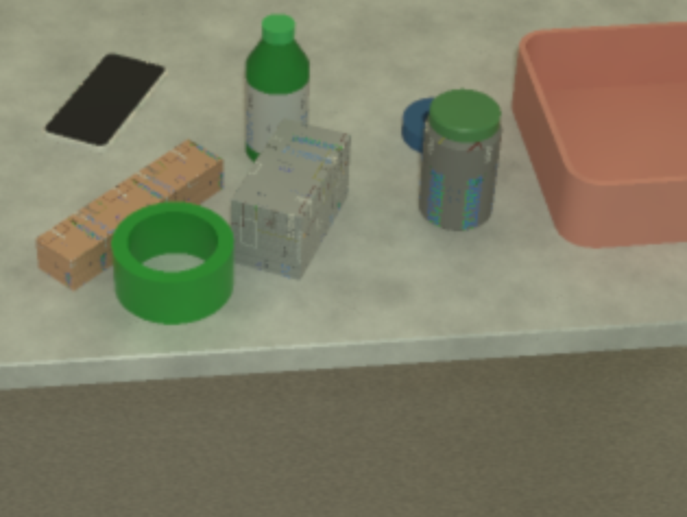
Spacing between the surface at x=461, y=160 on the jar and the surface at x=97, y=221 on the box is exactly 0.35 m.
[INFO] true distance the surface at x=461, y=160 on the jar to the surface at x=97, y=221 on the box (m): 0.35
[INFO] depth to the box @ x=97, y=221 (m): 1.62
